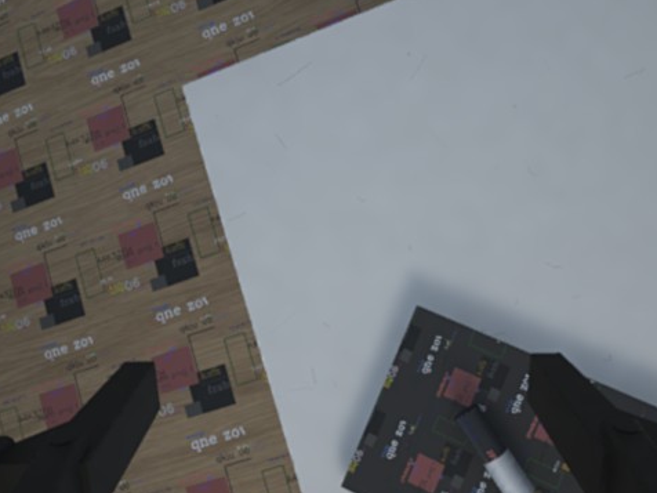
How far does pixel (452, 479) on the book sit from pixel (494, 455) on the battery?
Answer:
About 1.7 inches, straight-line.
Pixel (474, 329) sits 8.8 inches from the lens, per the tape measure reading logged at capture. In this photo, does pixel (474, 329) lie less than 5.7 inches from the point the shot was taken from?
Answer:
No
